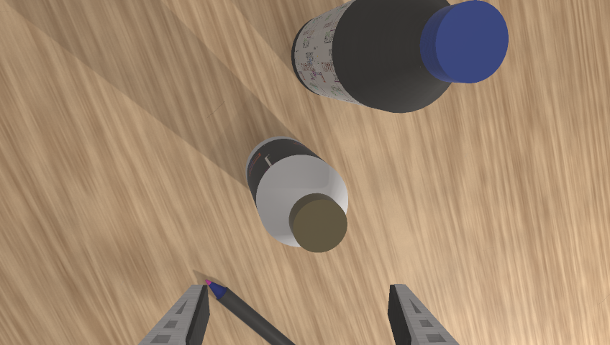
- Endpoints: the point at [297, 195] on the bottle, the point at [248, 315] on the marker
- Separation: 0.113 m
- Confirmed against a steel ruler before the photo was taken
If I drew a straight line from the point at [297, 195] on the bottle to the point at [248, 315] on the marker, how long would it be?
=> 0.113 m
